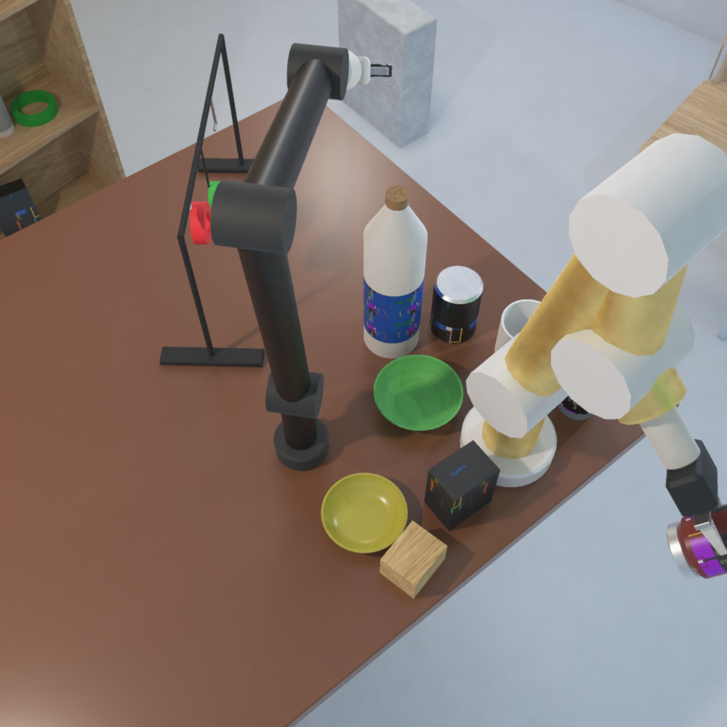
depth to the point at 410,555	1082 millimetres.
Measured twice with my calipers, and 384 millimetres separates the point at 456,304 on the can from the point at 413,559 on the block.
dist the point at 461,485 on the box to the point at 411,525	88 millimetres.
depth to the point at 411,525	1104 millimetres.
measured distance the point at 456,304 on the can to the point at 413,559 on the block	384 millimetres.
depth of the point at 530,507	1171 millimetres.
